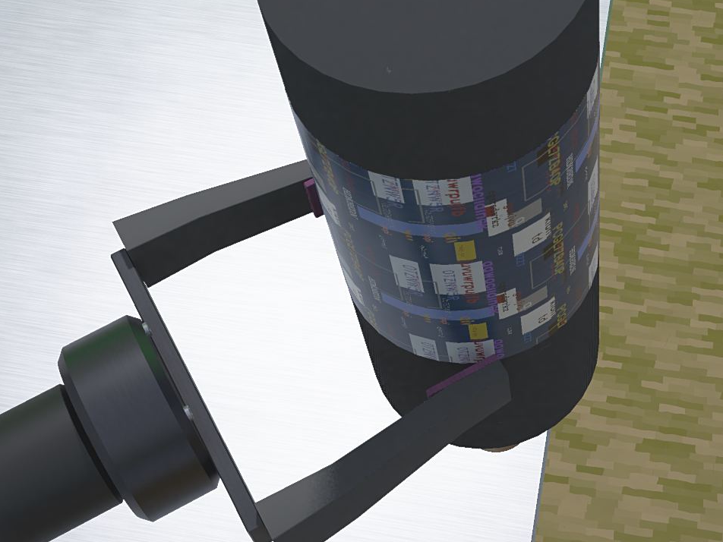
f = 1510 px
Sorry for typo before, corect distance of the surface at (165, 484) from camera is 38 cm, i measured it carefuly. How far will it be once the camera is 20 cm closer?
18 cm.

